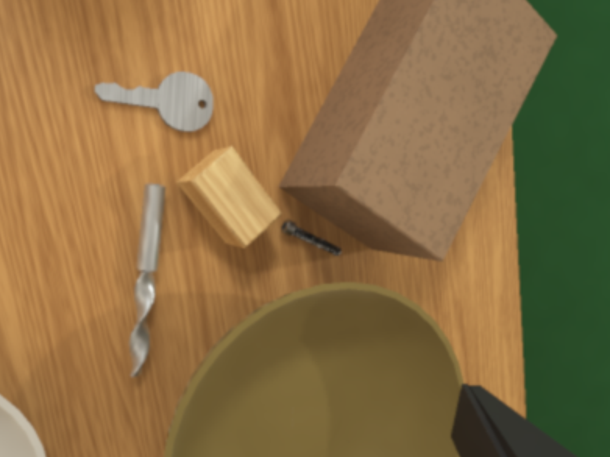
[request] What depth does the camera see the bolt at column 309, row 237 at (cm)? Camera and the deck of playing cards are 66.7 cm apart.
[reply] 26
